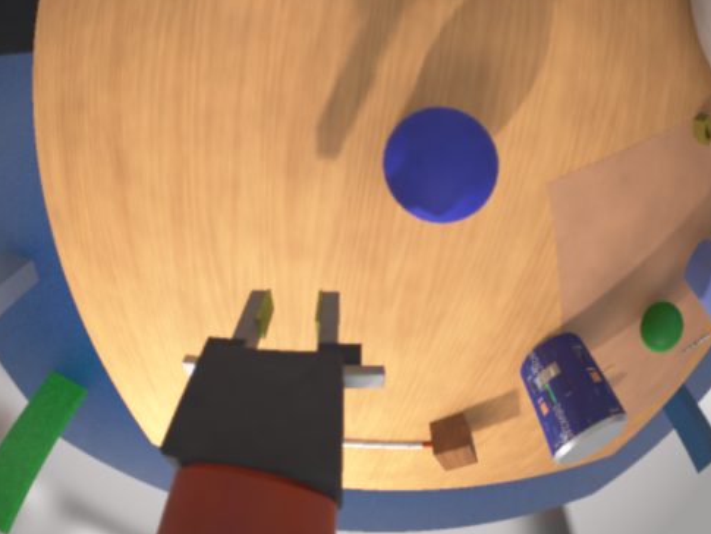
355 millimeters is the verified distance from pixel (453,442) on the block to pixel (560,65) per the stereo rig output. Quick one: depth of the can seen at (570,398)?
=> Roughly 199 millimeters.
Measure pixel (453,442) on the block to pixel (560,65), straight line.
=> 355 millimeters.
